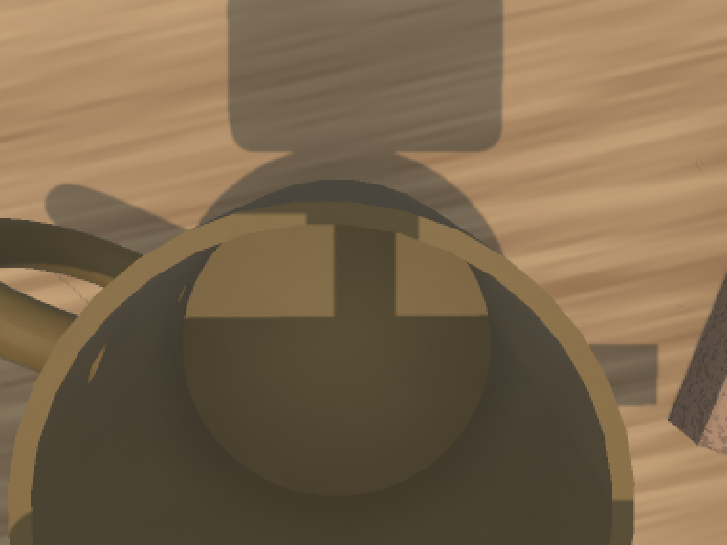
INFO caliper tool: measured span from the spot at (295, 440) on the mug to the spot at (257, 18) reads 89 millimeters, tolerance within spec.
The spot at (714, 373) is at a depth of 188 millimeters.
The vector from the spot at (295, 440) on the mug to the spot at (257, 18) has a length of 89 millimeters.
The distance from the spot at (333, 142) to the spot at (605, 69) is 59 millimeters.
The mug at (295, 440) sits 198 millimeters from the camera.
